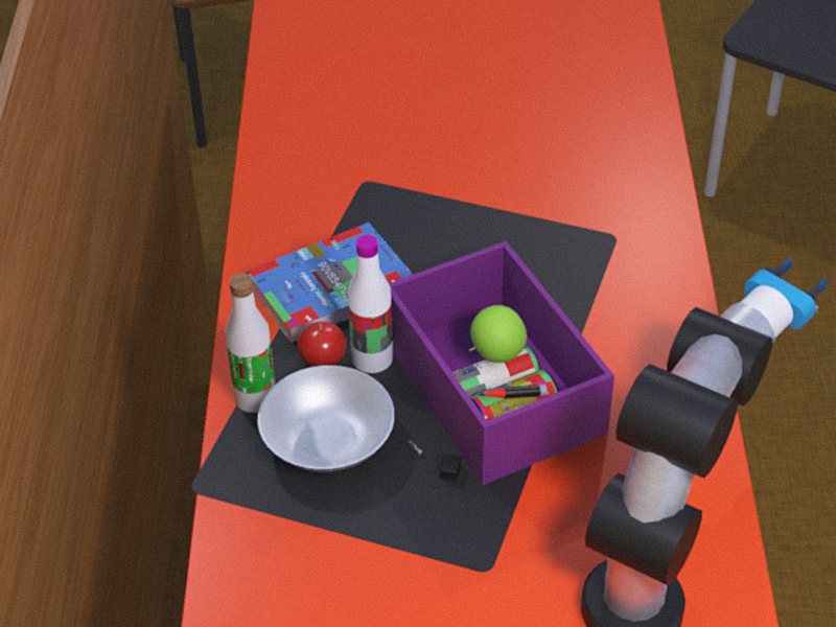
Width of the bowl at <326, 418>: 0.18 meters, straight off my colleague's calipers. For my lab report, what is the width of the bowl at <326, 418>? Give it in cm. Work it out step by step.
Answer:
Real size = 18.0 cm (as stated)
So the width is 18.0 cm.
